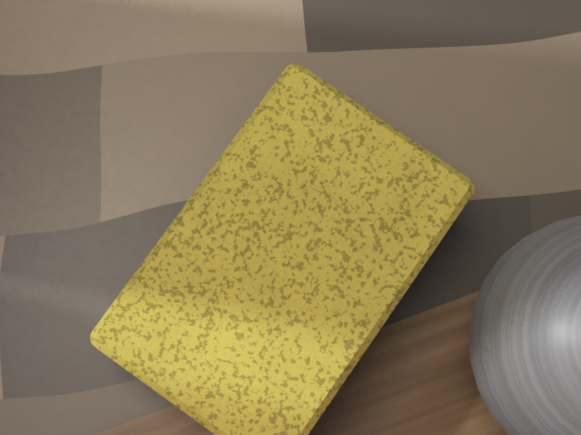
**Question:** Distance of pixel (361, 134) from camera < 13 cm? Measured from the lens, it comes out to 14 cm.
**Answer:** No.

